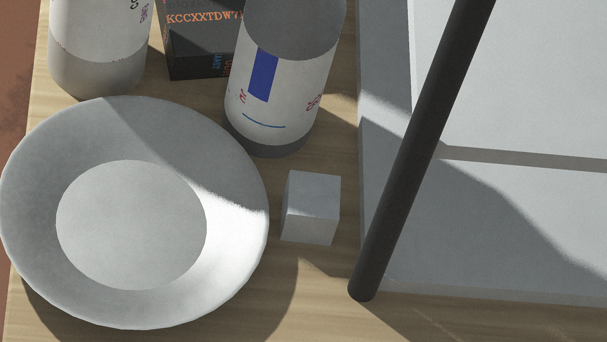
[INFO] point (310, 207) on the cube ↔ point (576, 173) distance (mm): 176
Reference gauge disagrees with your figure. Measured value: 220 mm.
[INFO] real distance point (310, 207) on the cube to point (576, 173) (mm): 220
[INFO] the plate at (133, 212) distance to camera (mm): 1267
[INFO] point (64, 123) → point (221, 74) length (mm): 136
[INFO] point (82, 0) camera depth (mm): 1221
